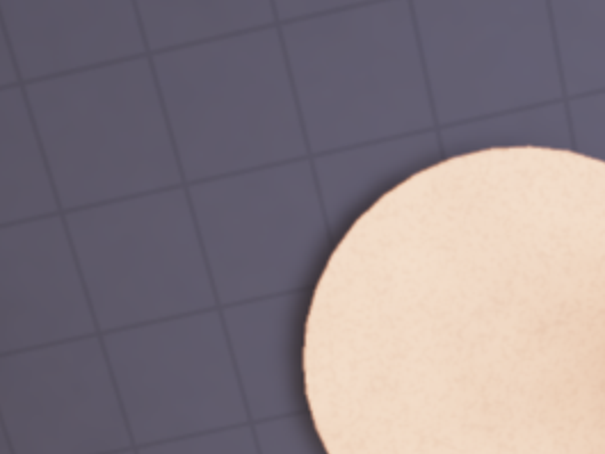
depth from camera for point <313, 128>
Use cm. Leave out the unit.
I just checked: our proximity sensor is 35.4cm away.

18.6

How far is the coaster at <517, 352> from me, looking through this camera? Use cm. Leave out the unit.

18.2

